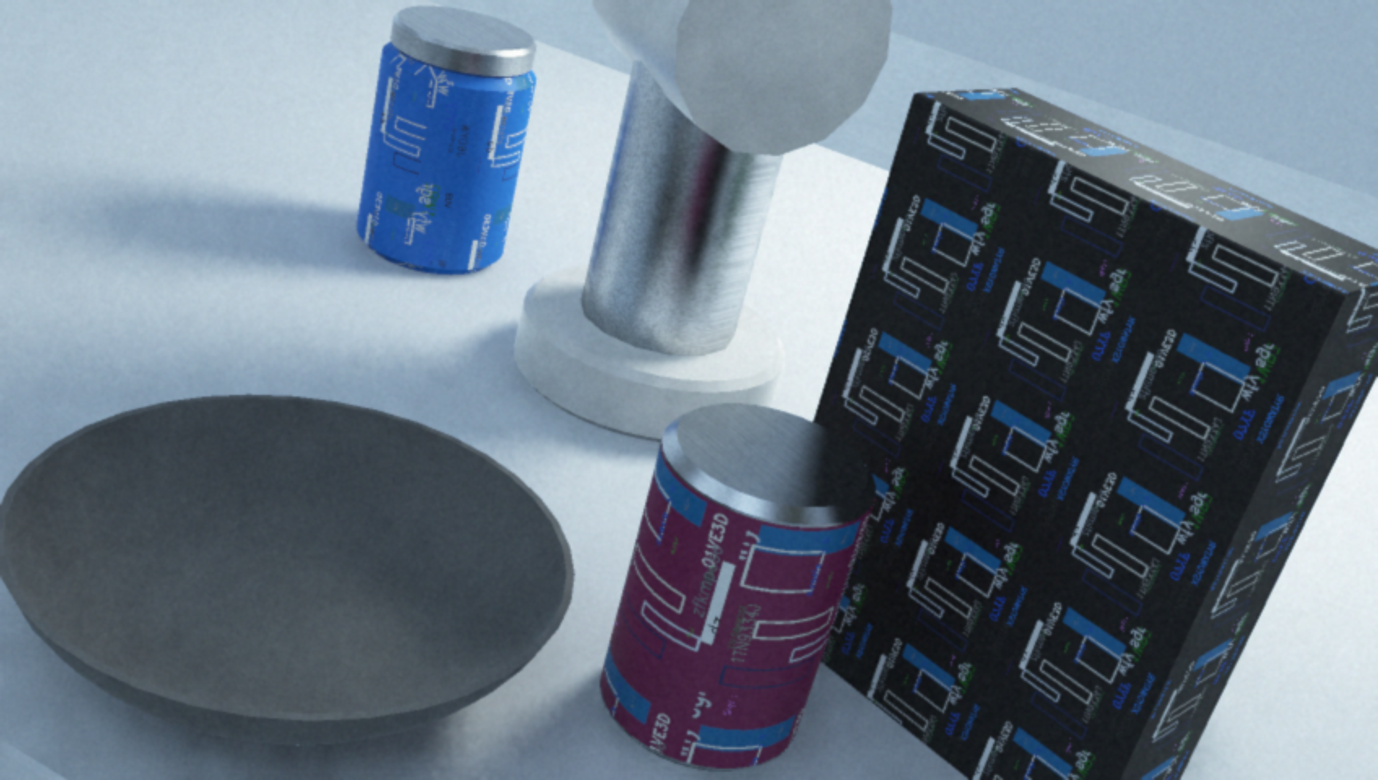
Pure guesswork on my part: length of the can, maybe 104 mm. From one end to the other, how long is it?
126 mm
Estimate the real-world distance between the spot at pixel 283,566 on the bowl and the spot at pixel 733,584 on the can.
183 mm
